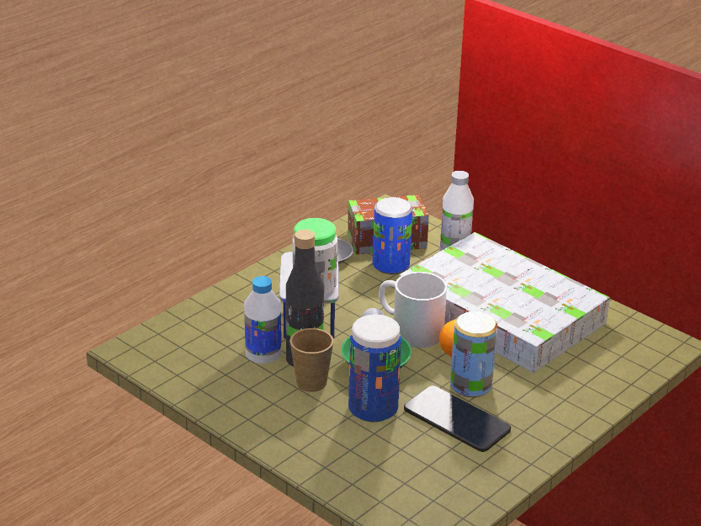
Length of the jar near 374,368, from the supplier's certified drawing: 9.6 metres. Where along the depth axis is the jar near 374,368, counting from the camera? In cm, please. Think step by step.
9.6 metres can't be right, so I'll go by the picture.
Real size ~ 16.2 cm
Opposite edges: (373, 421), (376, 315)
Apparent size = sqrt((376 - 373)**2 + (421 - 315)**2) = 106 px
Focal length ~ 1390 px
Distance = focal length * real size / apparent size = 1390 * 16.2 / 106 = 212.4 cm
